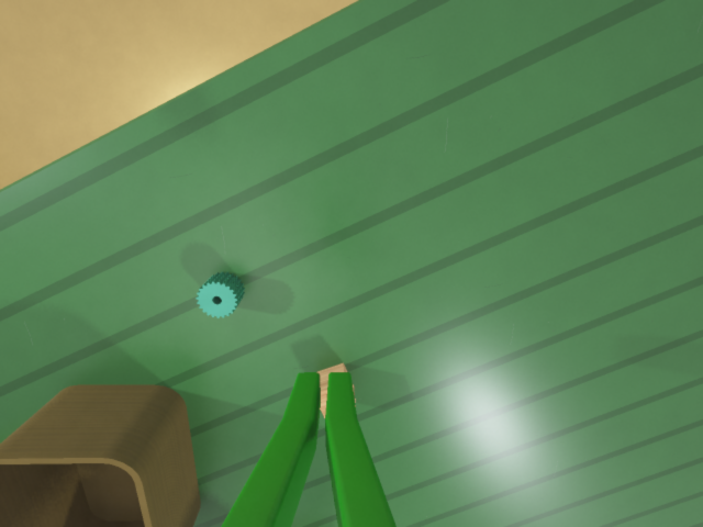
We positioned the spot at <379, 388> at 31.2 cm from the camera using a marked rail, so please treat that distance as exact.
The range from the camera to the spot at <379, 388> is 31.2 cm.
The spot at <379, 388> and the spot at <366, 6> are 30.7 cm apart.
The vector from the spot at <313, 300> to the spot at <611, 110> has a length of 27.2 cm.
